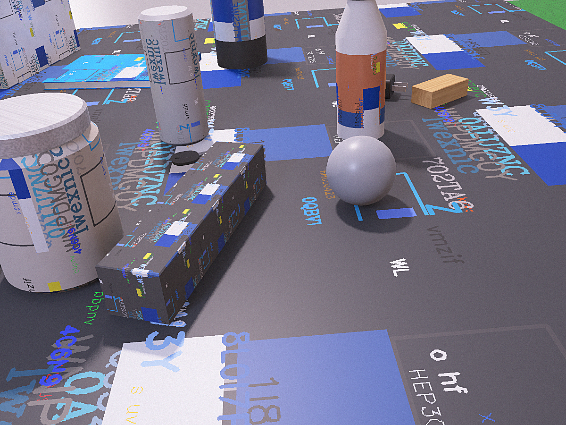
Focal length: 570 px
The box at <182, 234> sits 377 mm from the camera.
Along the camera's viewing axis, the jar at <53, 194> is 357 mm out.
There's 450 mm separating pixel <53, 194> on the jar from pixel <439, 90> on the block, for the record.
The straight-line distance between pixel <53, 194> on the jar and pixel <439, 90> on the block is 450 mm.
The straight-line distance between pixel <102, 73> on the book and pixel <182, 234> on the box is 528 mm.
